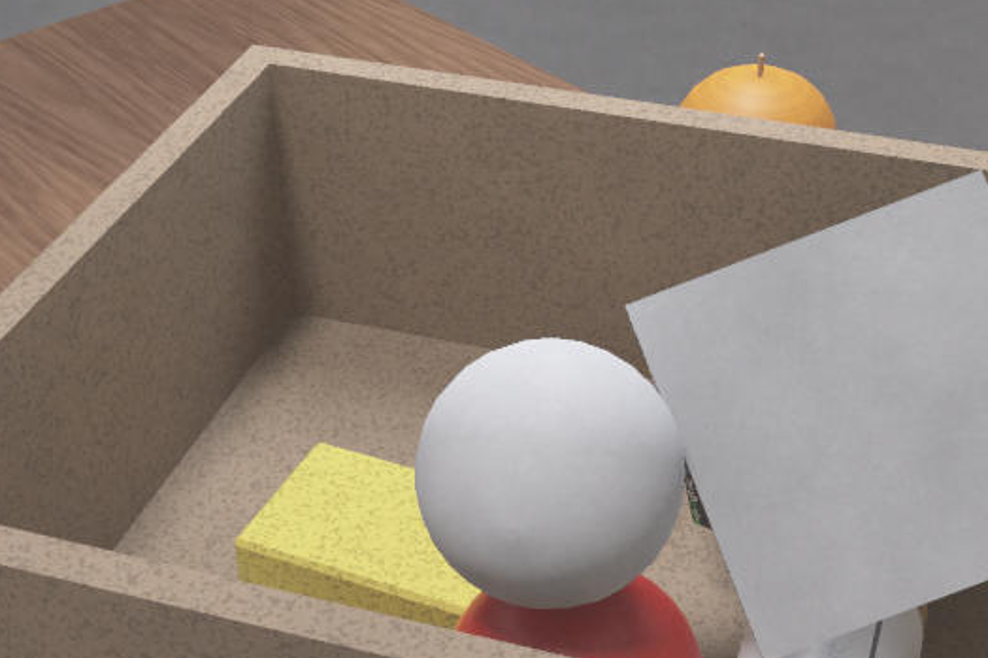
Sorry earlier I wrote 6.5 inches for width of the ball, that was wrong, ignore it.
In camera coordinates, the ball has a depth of 17.1 inches.
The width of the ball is 2.8 inches.
